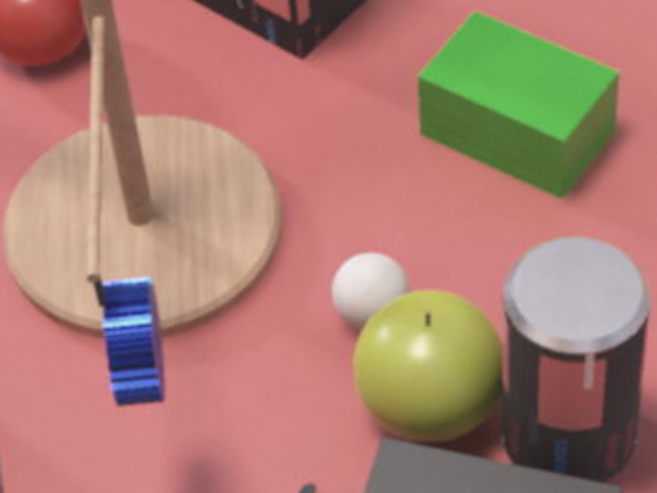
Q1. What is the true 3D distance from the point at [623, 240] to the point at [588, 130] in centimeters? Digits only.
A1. 6.1

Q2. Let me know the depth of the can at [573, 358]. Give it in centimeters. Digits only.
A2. 93

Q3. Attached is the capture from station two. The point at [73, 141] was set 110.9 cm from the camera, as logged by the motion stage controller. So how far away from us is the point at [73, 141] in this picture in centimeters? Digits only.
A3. 110.9

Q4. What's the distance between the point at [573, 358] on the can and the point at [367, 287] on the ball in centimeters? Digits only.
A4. 15.2

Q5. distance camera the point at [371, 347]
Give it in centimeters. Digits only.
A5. 96

